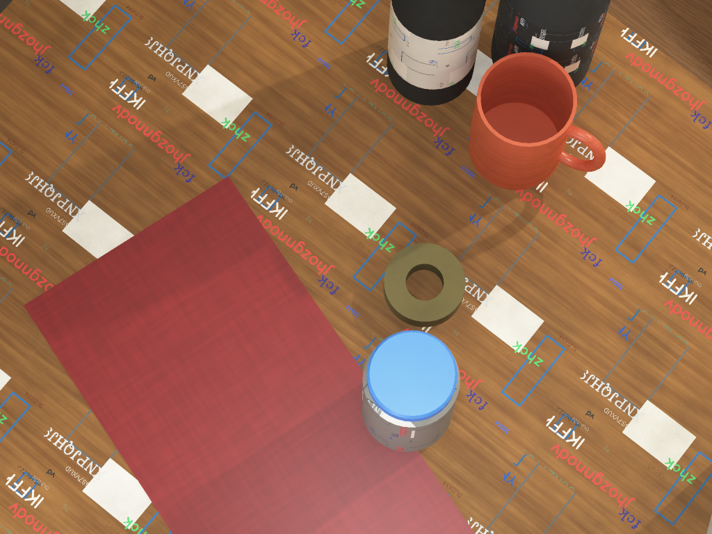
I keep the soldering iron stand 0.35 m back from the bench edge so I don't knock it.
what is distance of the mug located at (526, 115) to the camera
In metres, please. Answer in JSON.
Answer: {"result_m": 1.81}
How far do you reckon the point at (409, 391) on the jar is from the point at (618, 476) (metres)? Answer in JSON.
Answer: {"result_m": 0.22}
